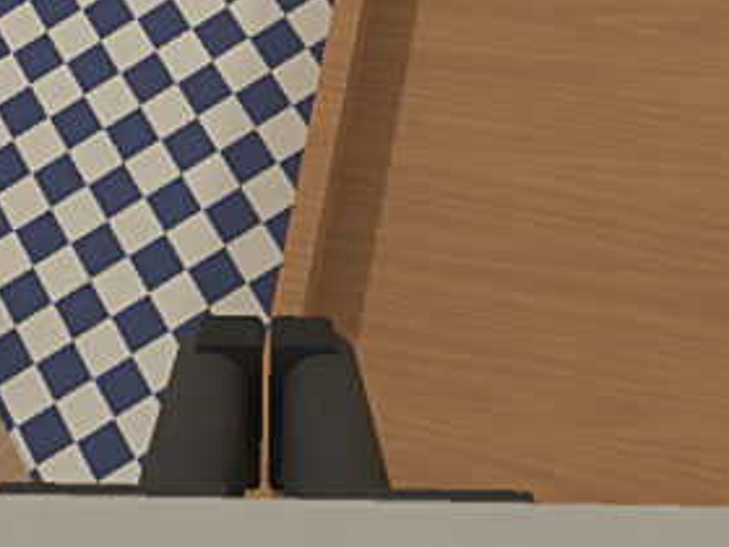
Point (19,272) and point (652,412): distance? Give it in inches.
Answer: 6
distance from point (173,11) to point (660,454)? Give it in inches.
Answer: 6
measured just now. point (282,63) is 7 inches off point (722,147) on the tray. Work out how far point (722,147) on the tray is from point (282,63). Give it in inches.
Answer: 7
